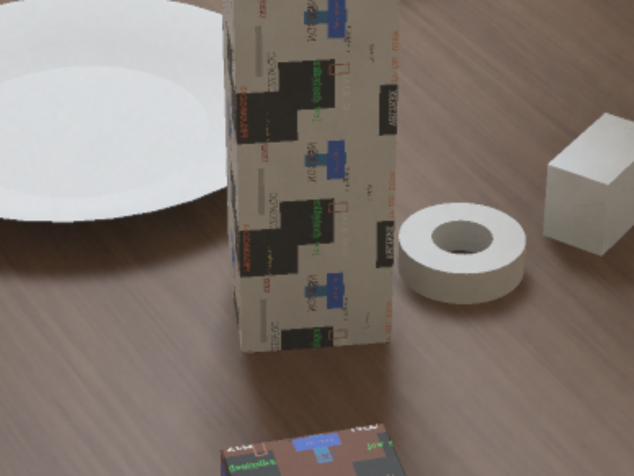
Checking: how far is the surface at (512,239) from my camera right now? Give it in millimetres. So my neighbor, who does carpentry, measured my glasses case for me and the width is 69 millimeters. 1101 millimeters
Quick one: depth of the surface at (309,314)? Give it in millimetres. 1043 millimeters
